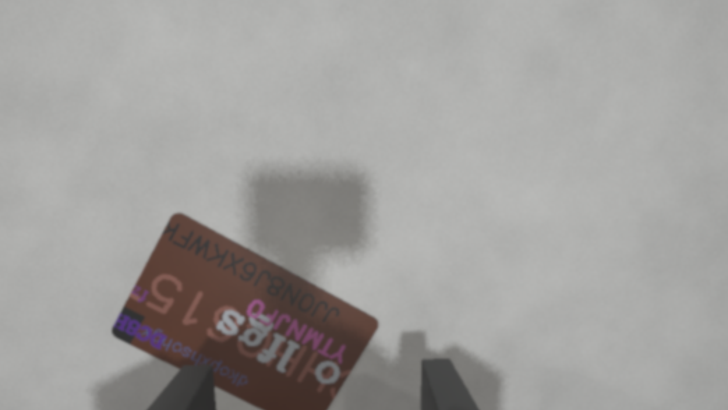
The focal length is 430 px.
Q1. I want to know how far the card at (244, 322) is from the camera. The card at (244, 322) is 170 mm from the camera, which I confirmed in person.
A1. No need to estimate: it's 170 mm.

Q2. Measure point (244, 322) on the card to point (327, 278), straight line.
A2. It comes to 37 mm.

